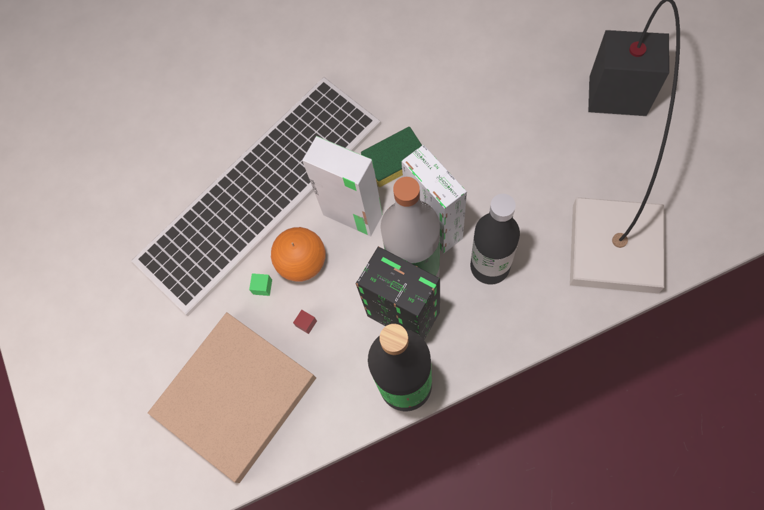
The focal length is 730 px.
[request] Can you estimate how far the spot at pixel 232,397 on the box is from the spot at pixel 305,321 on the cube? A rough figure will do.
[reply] In the real scene, the spot at pixel 305,321 on the cube and the spot at pixel 232,397 on the box are separated by 15 cm, point to point.
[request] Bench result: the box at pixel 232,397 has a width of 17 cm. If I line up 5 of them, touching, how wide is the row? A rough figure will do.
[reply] Going by the figure you gave, it's 85 cm.
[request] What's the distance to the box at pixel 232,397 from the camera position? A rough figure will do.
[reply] The camera is separated from the box at pixel 232,397 by 104 cm.
